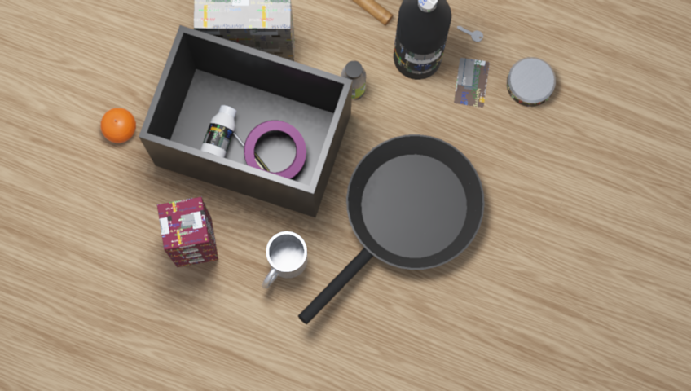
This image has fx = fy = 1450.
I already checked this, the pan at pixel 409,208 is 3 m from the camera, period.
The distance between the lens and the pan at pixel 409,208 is 3 m.
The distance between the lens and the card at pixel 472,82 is 3.1 m.
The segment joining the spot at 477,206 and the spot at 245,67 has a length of 0.6 m.
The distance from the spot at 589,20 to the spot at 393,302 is 0.7 m.
